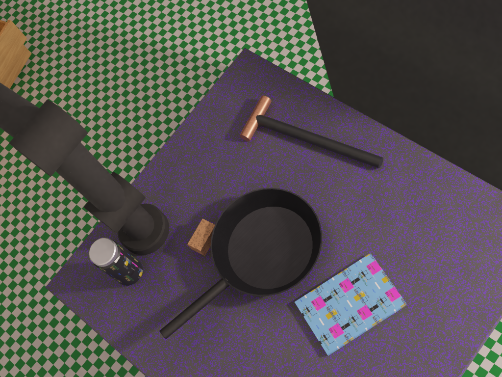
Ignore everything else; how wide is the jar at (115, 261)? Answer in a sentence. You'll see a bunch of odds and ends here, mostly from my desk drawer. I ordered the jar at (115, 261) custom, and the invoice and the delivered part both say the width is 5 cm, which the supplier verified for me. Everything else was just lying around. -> The true width of the jar at (115, 261) is 5 cm.
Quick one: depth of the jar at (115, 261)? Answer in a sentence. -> The z-distance from the camera to the jar at (115, 261) is 120 cm.
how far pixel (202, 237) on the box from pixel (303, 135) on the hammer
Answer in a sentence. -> As the crow flies, pixel (202, 237) on the box to pixel (303, 135) on the hammer is 26 cm.
